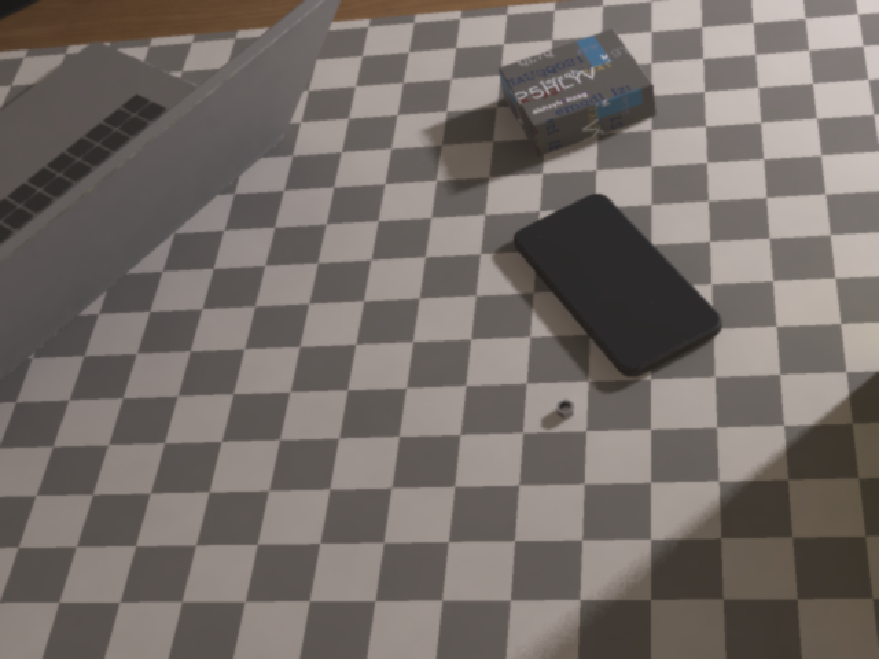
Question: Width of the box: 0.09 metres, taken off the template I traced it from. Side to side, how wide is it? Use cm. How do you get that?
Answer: Real size = 9.0 cm (as stated)
Answer: 9.0 cm
